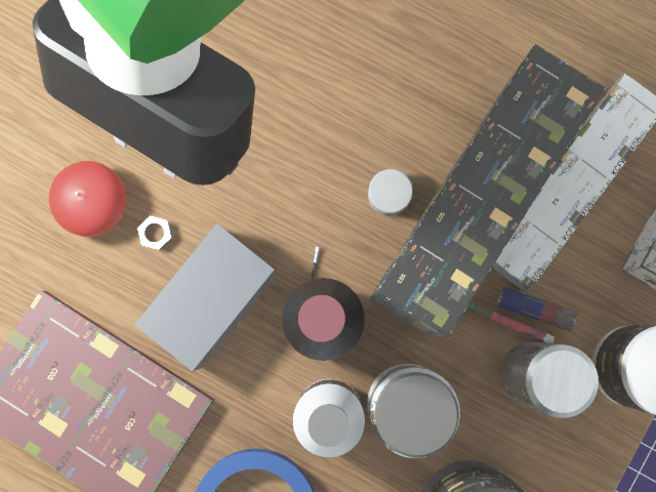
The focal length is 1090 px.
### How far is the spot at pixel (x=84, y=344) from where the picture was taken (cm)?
Somewhere near 90.5 cm.

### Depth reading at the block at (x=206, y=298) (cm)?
It's about 86.6 cm away.

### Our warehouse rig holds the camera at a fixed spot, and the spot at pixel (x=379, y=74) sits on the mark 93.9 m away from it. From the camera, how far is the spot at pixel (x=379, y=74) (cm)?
93.9 m can't be right. It looks like about 93.9 cm.

